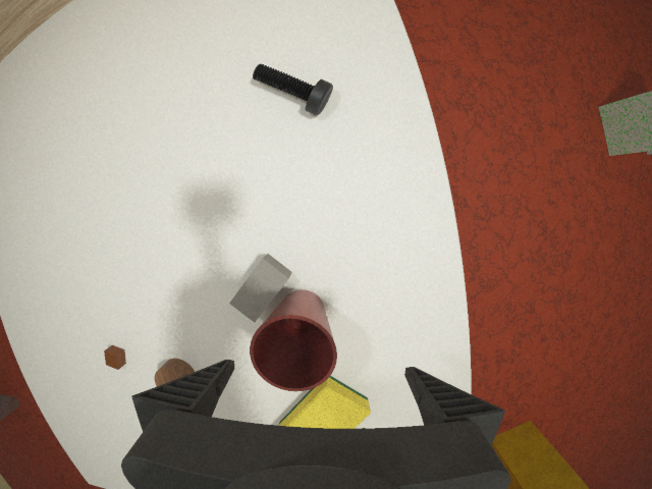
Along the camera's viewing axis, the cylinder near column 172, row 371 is 32 cm out.
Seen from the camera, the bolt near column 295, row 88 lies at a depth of 28.1 cm.
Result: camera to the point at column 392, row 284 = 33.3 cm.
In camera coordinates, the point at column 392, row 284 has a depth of 33.3 cm.
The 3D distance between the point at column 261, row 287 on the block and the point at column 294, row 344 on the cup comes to 6.8 cm.
